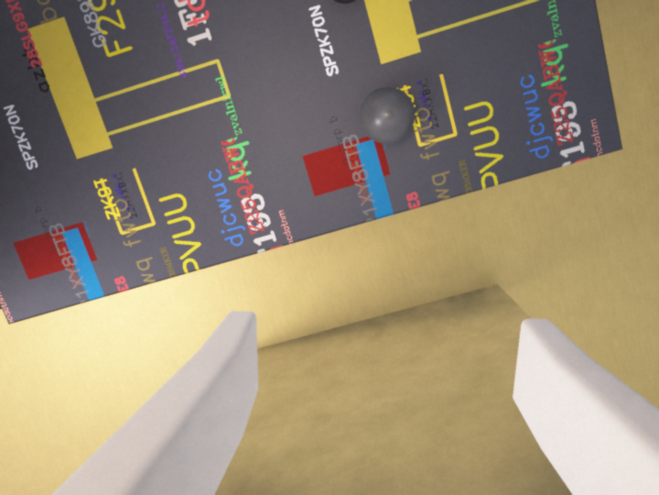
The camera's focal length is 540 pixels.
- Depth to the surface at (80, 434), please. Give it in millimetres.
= 1263
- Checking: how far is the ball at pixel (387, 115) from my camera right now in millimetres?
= 396
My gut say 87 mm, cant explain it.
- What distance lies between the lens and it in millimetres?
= 396
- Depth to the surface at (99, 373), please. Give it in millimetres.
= 1229
